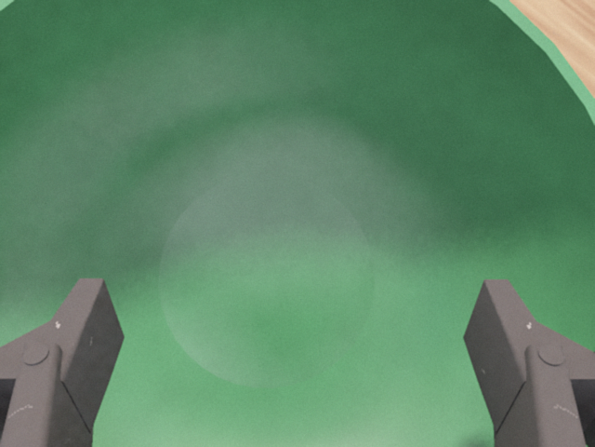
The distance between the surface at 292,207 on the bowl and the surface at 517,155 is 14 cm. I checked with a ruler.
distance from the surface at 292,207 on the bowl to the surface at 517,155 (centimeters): 14
